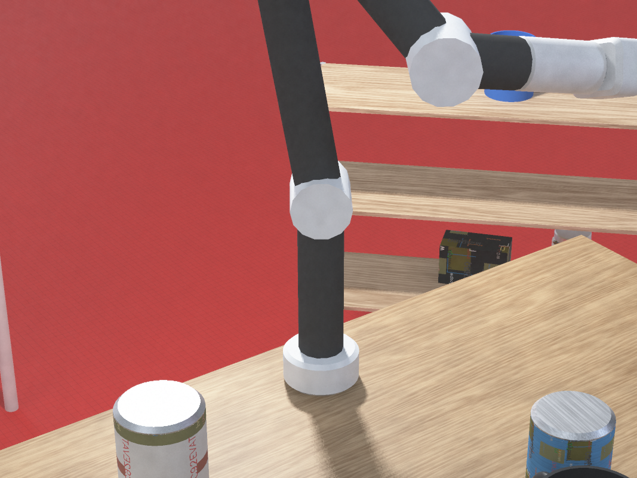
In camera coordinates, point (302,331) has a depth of 51.8 inches.
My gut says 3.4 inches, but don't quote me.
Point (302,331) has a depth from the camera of 51.8 inches.
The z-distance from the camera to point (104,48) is 193.2 inches.
